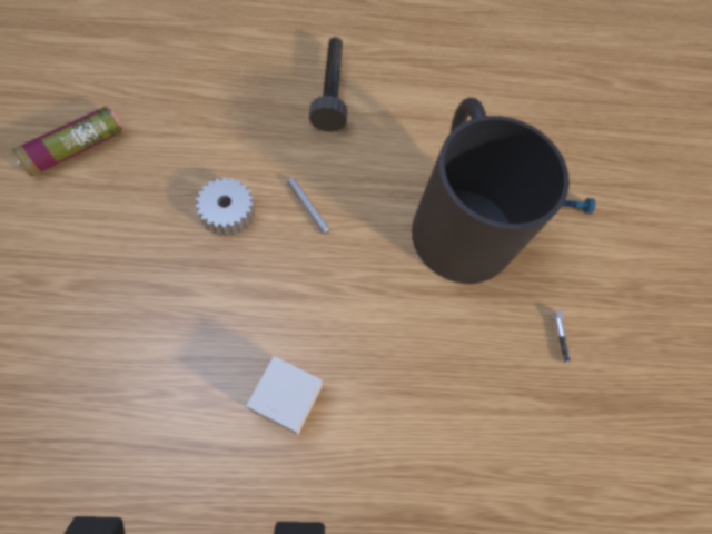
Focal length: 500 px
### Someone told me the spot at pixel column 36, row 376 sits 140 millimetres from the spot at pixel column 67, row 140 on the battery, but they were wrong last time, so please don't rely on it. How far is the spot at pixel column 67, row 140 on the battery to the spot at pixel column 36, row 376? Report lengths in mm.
160 millimetres

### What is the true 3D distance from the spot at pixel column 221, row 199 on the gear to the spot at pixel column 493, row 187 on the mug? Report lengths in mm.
192 millimetres

